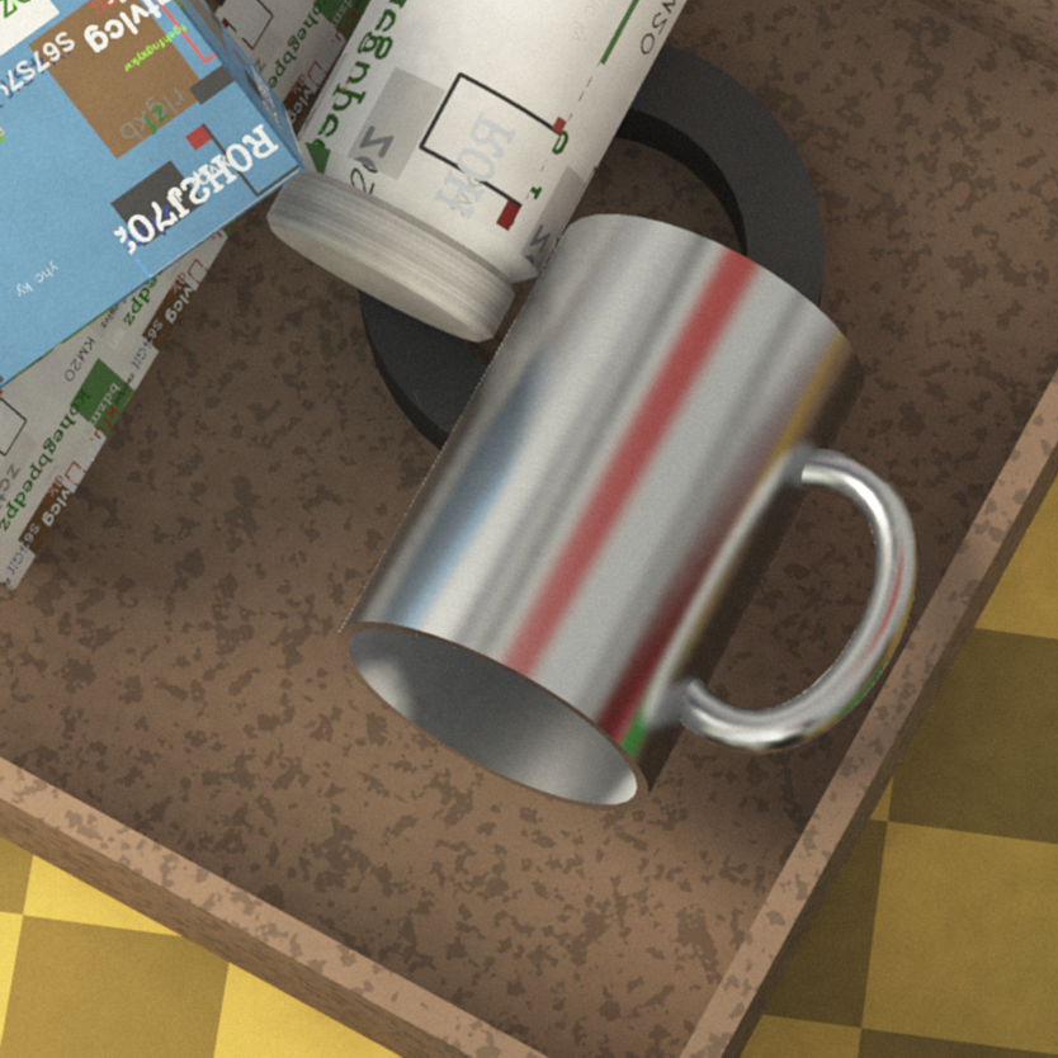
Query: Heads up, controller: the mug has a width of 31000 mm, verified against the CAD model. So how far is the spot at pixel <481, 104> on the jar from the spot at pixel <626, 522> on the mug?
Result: Somewhere around 110 mm.
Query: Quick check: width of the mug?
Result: Roughly 111 mm. The 31000 mm figure must have the wrong number or unit.
